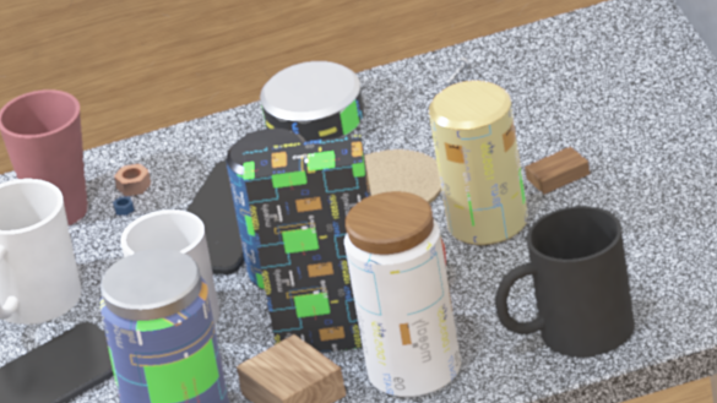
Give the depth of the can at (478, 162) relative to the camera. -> around 4.01 metres
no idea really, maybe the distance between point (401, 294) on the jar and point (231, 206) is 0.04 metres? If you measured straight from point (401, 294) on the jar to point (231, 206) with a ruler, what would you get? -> around 0.34 metres
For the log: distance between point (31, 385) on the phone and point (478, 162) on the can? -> around 0.4 metres
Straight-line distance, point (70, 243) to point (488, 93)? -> around 0.36 metres
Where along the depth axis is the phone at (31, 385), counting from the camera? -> around 3.98 metres
